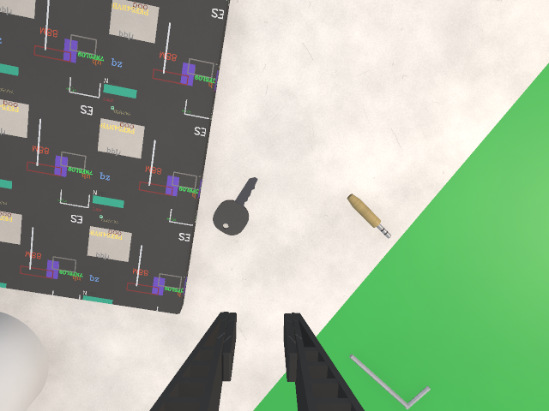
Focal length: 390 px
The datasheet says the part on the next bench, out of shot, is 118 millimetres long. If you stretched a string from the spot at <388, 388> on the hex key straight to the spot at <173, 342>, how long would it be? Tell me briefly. Around 170 millimetres.
